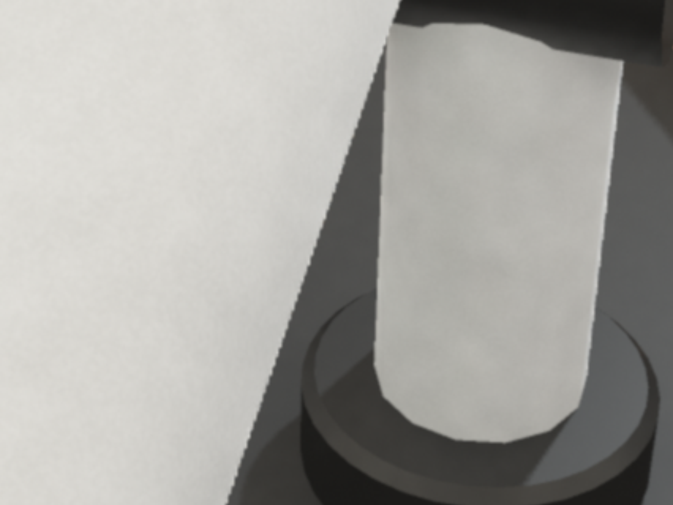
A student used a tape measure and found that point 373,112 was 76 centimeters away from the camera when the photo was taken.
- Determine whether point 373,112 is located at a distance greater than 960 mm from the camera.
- no
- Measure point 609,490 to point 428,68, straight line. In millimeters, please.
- Straight line: 141 mm.
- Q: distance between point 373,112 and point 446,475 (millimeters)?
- It comes to 245 mm.
